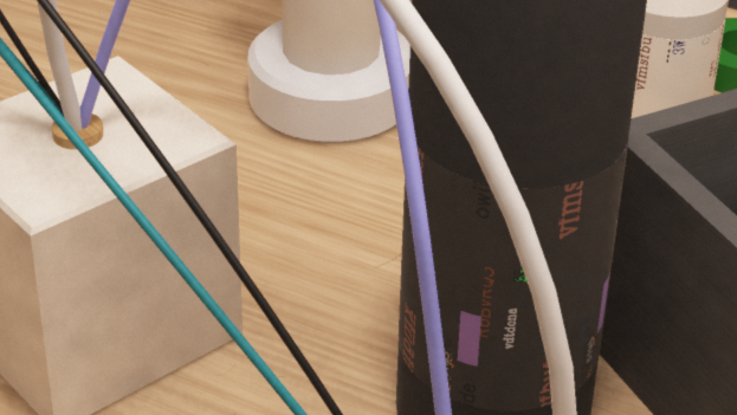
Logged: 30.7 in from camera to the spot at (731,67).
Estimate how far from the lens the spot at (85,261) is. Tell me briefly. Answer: Depth: 22.1 in.
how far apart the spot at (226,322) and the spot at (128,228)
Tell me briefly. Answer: Straight line: 4.8 in.
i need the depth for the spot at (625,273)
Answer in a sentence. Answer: The depth is 23.6 in.
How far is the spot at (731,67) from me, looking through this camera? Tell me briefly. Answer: 30.7 in from the camera.
